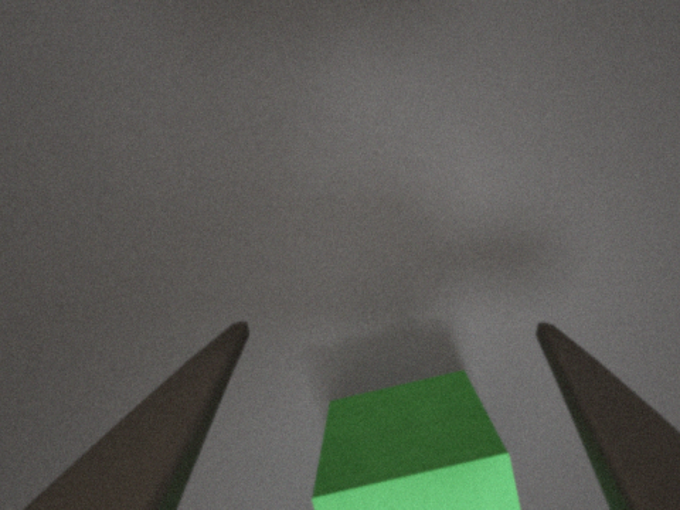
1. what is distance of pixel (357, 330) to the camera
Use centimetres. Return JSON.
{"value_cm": 14}
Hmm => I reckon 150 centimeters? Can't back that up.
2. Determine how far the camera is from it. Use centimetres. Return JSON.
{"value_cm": 14}
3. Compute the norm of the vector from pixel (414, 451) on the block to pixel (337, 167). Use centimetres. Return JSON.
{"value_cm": 8.2}
